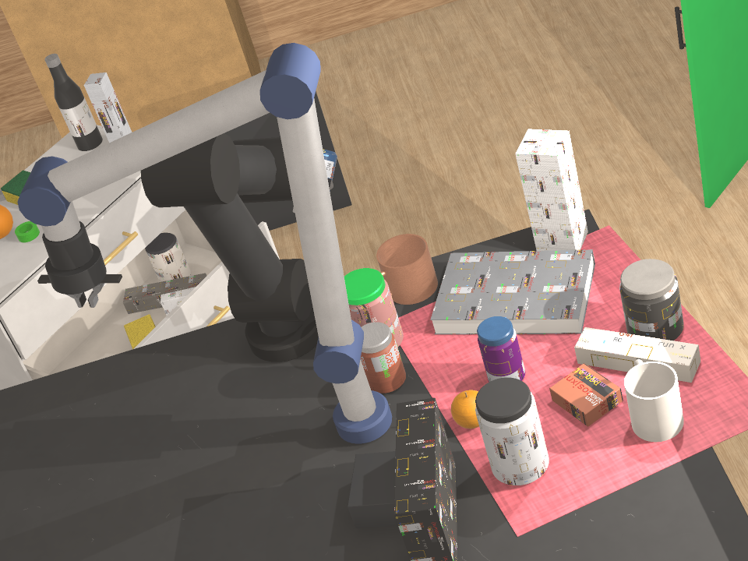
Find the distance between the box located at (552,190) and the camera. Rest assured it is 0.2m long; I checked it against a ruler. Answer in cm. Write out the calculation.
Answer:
Actual span = 20.0 cm (as stated)
Edge pixels: (539, 129), (562, 250)
Span in the image = sqrt((562 - 539)**2 + (250 - 129)**2) = 123 px
Focal length ~ 1420 px
Distance = focal length * actual span / span in the image = 1420 * 20.0 / 123 = 230.9 cm
